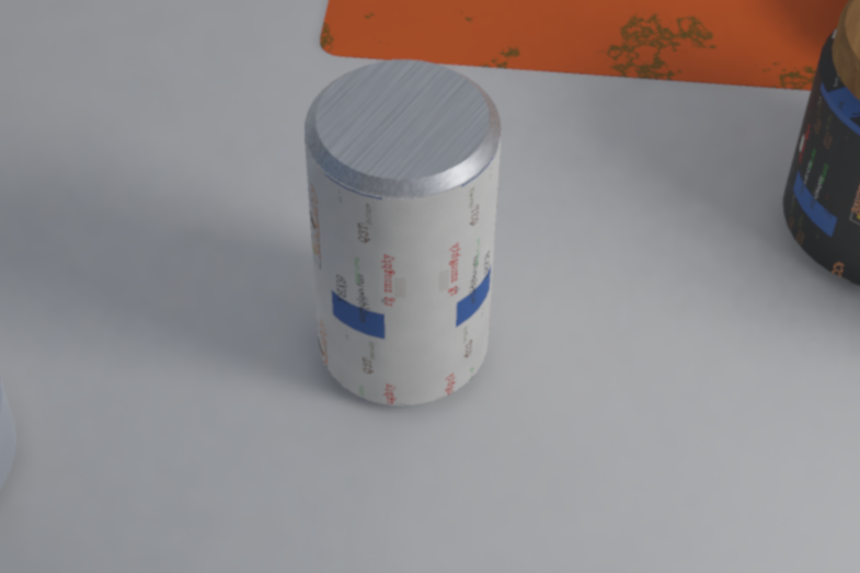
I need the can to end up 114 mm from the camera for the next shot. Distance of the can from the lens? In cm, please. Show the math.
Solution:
Actual size ~ 6.3 cm
Endpoints: (311, 232), (494, 232)
Size in pixels = 494 - 311 = 183 px
Focal length ~ 1560 px
Depth = focal length * actual size / size in pixels = 1560 * 6.3 / 183 = 53.7 cm
